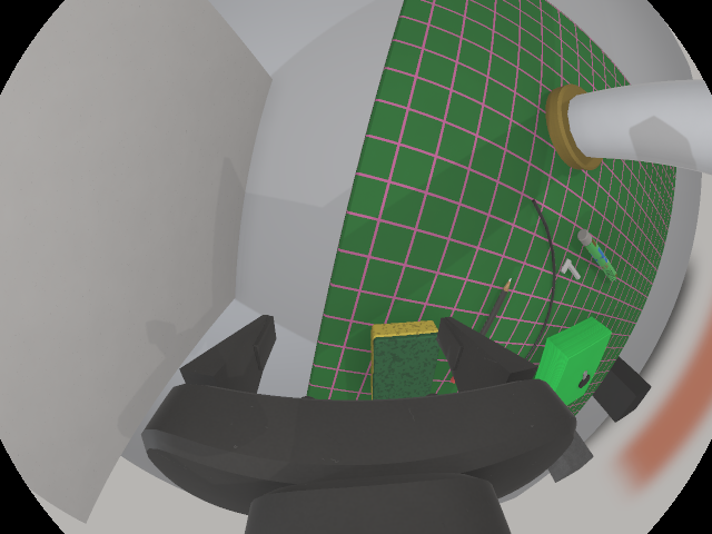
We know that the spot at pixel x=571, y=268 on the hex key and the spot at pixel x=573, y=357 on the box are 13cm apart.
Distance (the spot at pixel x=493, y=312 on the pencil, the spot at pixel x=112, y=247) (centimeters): 63.9
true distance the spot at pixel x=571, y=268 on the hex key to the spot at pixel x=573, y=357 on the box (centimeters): 13
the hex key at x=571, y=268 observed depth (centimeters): 24.5
